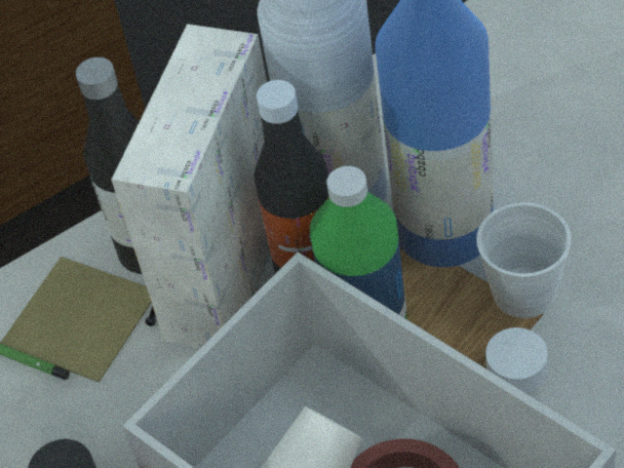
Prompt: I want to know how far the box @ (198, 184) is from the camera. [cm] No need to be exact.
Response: 120 centimeters

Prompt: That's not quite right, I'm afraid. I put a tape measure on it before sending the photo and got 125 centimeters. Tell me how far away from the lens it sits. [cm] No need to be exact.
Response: 125 centimeters

